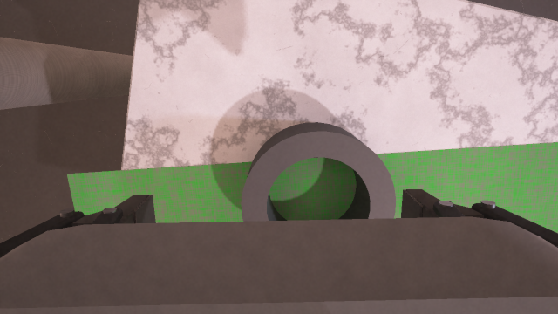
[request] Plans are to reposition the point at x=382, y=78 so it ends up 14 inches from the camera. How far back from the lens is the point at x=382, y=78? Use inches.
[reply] approx. 10.8 inches
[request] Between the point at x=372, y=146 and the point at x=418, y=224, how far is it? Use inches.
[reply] approx. 8.9 inches
